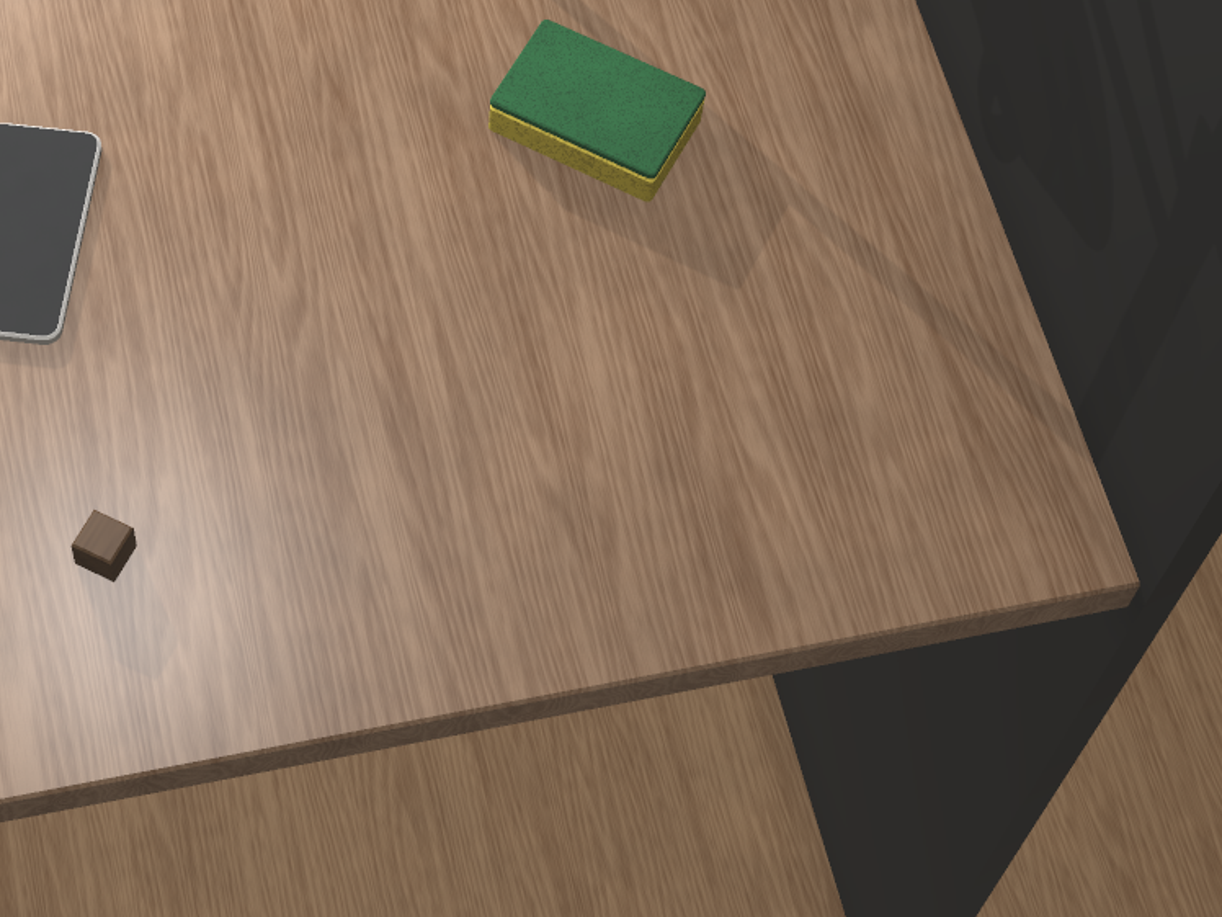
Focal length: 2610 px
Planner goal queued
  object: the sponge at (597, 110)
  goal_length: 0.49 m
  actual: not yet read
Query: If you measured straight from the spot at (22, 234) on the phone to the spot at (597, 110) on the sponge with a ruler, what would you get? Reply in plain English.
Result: The 3D distance between the spot at (22, 234) on the phone and the spot at (597, 110) on the sponge comes to 0.34 m.
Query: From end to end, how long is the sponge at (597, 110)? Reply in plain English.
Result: The longest visible dimension of the sponge at (597, 110) is 0.11 m.
